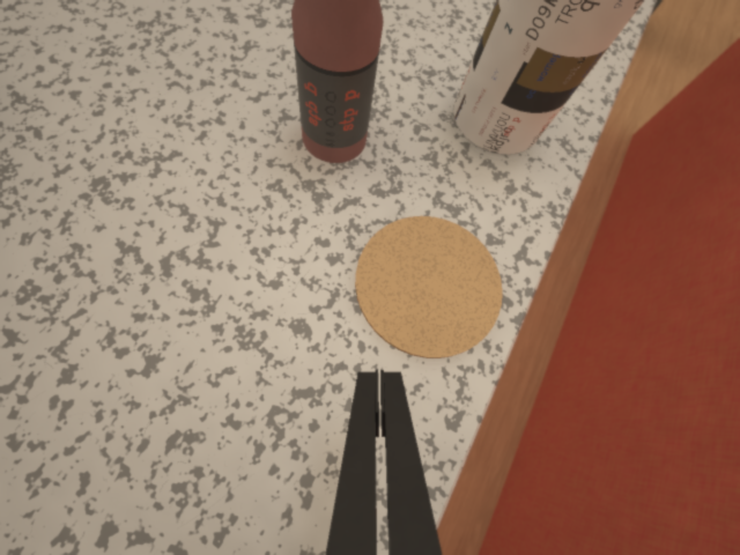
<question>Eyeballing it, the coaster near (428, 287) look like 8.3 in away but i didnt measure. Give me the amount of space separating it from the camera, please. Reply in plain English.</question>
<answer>It's about 8.5 in away.</answer>
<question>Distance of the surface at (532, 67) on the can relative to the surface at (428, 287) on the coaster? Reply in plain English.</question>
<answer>My estimate is 5.1 in.</answer>
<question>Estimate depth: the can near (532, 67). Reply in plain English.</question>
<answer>Looks like 7.7 in.</answer>
